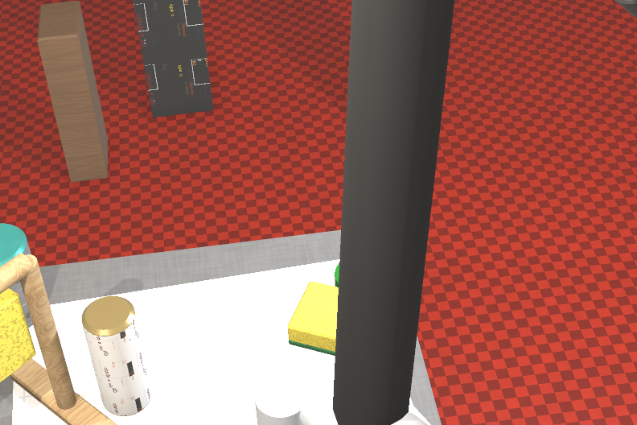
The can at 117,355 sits 1.12 metres from the camera.
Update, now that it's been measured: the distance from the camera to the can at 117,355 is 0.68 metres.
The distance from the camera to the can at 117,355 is 0.68 metres.
